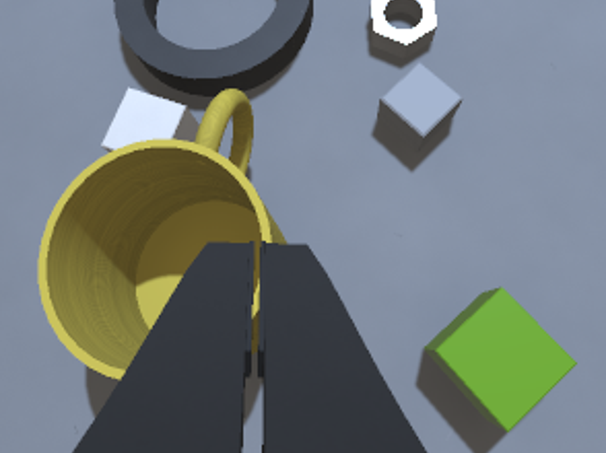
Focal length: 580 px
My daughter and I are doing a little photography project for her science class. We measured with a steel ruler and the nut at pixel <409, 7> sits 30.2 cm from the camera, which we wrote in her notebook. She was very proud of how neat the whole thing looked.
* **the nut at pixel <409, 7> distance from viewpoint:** 30.2 cm
